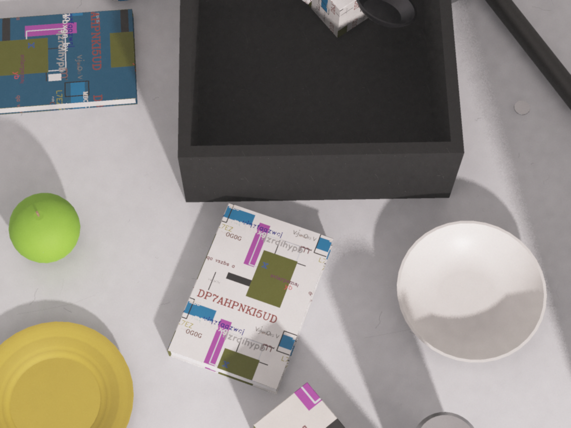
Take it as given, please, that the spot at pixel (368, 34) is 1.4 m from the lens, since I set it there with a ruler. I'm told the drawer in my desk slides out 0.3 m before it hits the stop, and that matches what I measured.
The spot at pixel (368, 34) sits 1.4 m from the camera.
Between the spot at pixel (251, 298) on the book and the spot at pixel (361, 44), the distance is 0.3 m.
